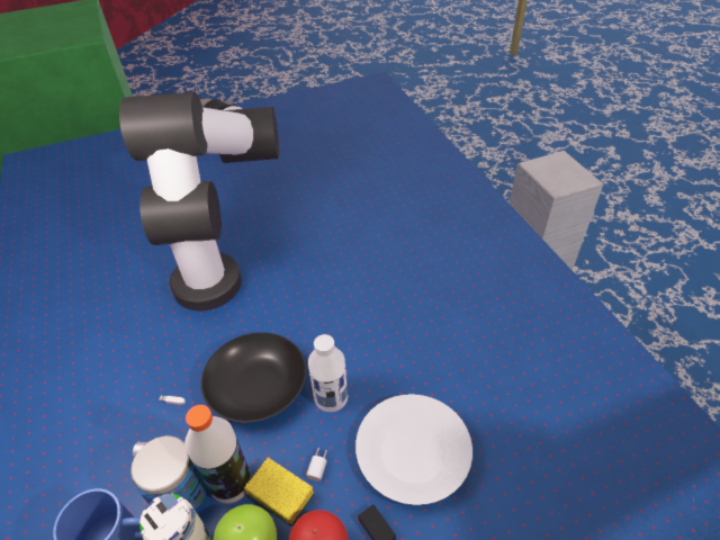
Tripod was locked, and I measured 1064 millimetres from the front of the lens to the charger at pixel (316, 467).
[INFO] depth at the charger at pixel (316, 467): 1064 millimetres
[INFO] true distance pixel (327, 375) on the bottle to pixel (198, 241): 460 millimetres
